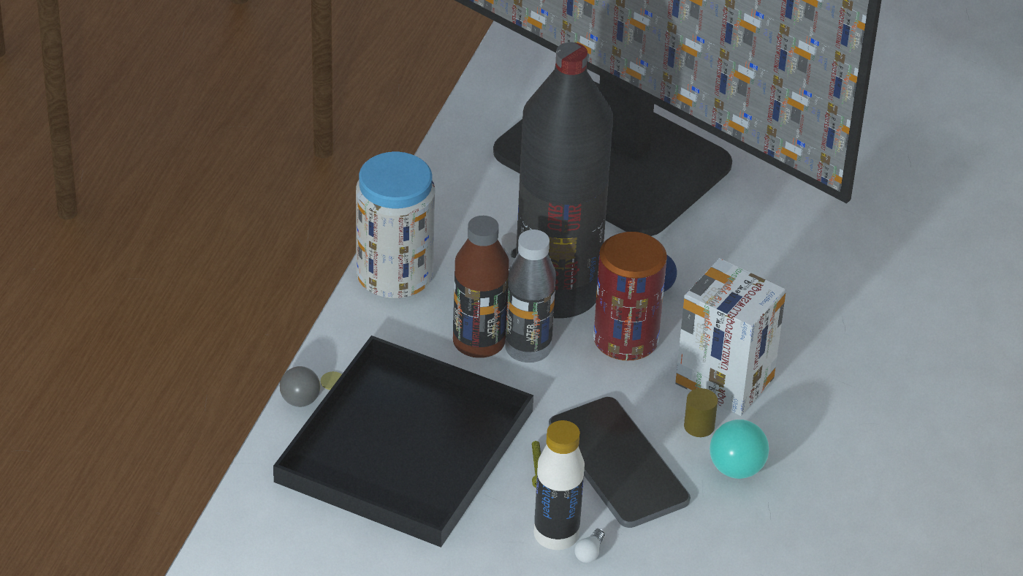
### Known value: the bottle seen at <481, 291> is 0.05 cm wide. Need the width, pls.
0.05 cm can't be right. It looks like about 0.05 meters.

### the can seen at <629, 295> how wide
Around 0.06 meters

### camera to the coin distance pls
Around 2.88 meters

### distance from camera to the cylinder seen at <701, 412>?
Around 2.82 meters

